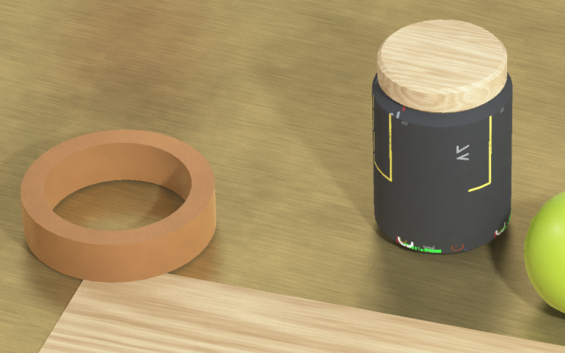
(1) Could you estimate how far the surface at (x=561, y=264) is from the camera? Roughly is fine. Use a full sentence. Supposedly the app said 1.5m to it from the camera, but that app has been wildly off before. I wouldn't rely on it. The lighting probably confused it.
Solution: Seen from the camera, the surface at (x=561, y=264) lies at a depth of 1.7m.
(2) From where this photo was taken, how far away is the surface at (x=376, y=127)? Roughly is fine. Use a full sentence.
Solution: The depth of the surface at (x=376, y=127) is 1.8m.
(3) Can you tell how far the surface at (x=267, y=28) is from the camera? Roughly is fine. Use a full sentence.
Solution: The z-distance from the camera to the surface at (x=267, y=28) is 2m.
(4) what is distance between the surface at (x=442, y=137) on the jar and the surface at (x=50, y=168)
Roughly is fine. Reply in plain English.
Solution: Straight-line distance, the surface at (x=442, y=137) on the jar to the surface at (x=50, y=168): 0.2m.
